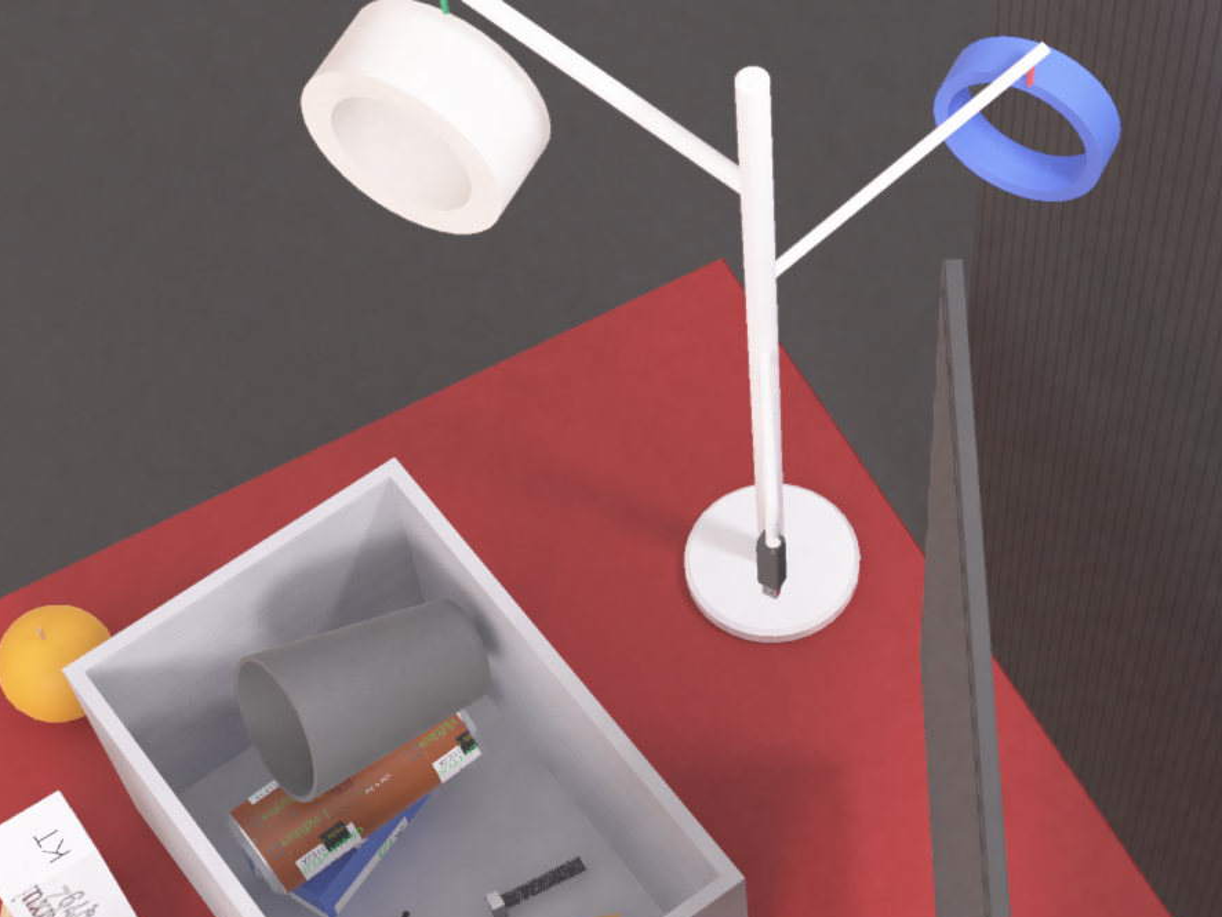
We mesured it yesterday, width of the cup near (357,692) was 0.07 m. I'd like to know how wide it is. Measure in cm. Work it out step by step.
Real size = 7.0 cm (your figure)
So the width is 7.0 cm.
